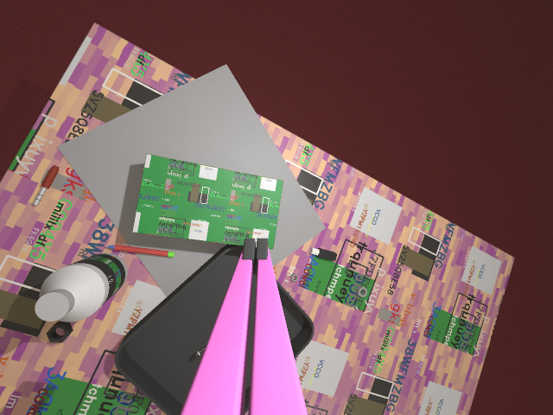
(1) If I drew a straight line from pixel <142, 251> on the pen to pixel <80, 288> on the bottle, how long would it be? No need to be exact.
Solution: 13 centimetres
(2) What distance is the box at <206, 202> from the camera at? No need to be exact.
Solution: 40 centimetres
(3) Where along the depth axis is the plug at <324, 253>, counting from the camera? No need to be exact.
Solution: 52 centimetres
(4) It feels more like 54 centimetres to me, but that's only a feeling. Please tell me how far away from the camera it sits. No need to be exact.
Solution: 52 centimetres
